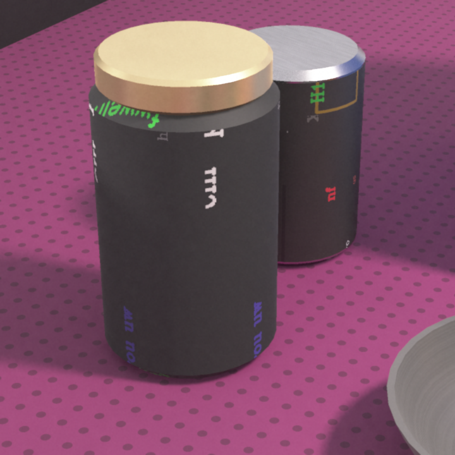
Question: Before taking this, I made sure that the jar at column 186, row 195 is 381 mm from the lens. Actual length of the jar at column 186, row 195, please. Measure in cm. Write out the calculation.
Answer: Distance from the camera = 38.1 cm (given)
Opposite edges: (184, 21), (184, 378)
Apparent size = 378 - 21 = 357 px
Focal length ≈ 1180 px
Real size = distance from the camera × apparent size / focal length = 38.1 × 357 / 1180 = 11.5 cm
